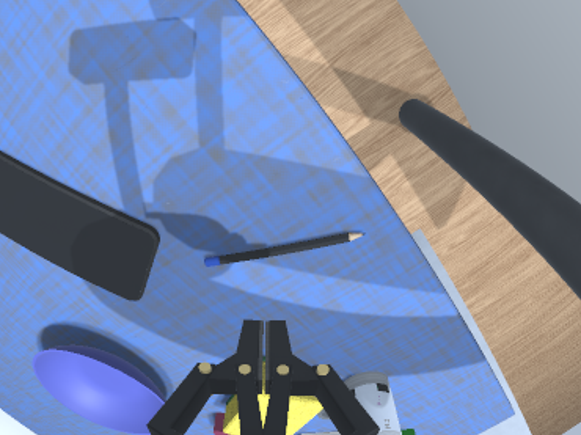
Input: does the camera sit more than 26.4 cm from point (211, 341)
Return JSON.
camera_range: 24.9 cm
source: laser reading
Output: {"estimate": false}
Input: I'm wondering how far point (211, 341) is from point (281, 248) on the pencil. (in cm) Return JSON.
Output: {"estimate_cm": 10.4}
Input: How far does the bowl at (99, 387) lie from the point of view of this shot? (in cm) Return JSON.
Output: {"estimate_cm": 28.9}
